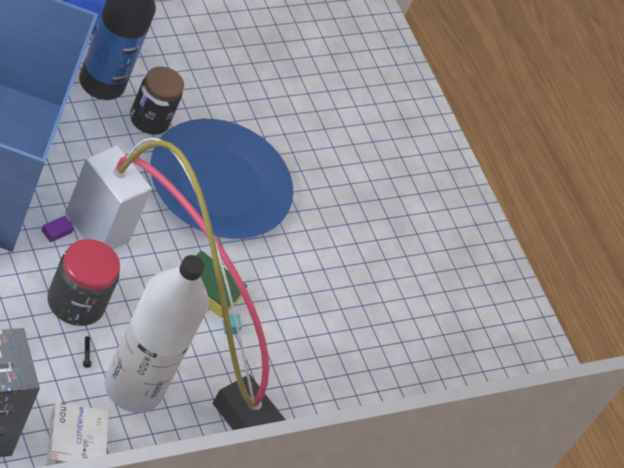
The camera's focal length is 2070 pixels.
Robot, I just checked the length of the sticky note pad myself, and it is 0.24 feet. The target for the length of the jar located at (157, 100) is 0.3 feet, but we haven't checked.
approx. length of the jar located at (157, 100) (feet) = 0.4
